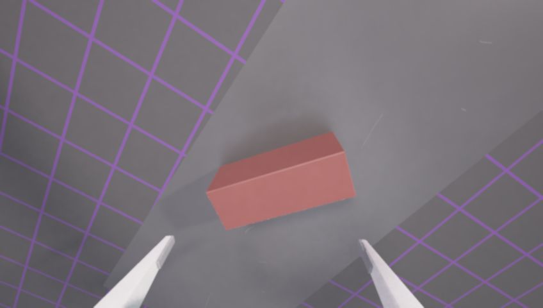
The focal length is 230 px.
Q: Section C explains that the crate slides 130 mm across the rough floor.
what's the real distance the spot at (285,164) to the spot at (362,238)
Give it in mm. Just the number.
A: 134
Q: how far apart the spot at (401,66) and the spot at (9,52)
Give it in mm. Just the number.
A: 305
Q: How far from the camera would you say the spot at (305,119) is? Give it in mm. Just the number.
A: 194
